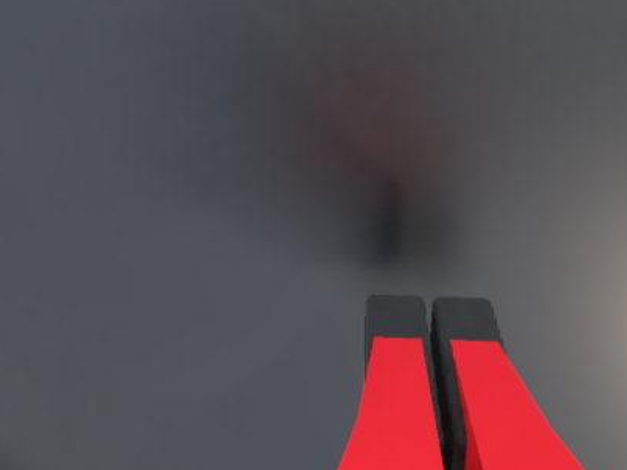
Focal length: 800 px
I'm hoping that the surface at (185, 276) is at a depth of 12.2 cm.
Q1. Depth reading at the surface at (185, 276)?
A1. Maybe 12.3 cm.

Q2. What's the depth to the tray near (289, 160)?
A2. I'd say 11.4 cm.

